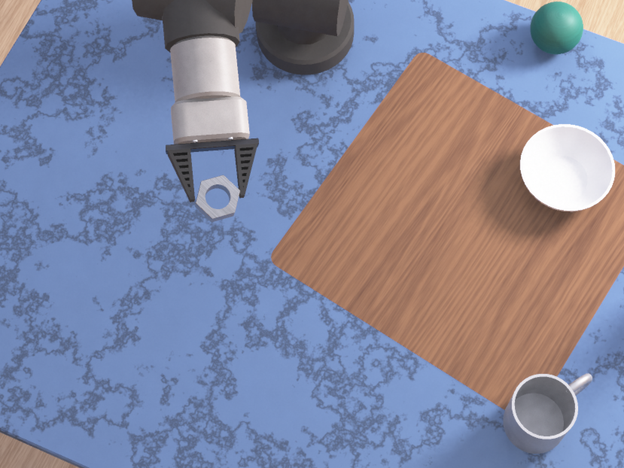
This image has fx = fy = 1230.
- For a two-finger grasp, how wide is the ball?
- 0.065 metres
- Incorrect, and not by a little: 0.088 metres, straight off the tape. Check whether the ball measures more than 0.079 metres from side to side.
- yep
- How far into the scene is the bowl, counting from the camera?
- 2.049 metres
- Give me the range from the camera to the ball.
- 2.064 metres
